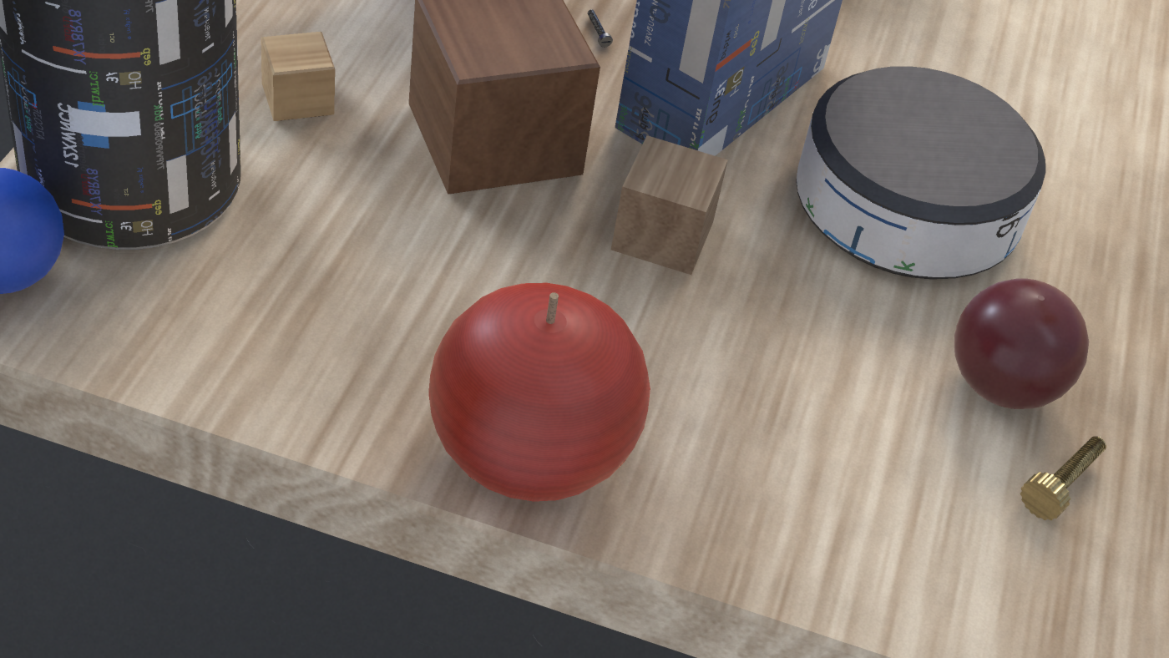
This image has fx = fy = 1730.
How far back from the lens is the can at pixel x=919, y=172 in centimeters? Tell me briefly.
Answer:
Maybe 60.1cm.
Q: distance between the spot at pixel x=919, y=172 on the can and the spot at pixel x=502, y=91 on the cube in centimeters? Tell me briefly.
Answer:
My estimate is 14.7cm.
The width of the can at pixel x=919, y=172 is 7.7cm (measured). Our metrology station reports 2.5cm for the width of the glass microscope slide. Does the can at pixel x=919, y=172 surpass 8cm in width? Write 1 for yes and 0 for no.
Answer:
0
